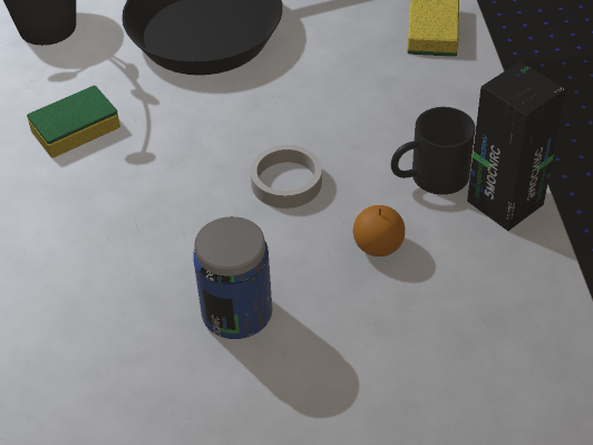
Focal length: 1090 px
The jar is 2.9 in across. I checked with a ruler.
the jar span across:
2.9 in
